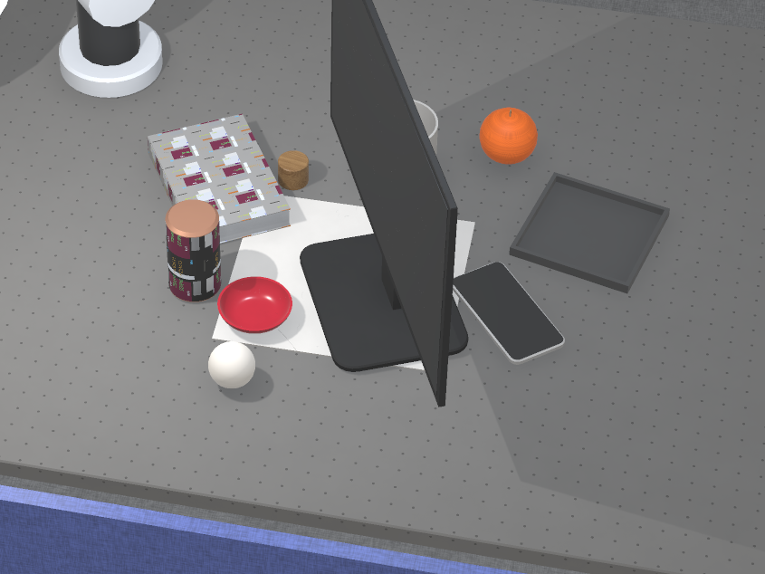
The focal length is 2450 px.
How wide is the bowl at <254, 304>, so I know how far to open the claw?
Somewhere near 0.09 m.
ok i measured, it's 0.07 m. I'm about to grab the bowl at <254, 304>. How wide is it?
0.07 m wide.
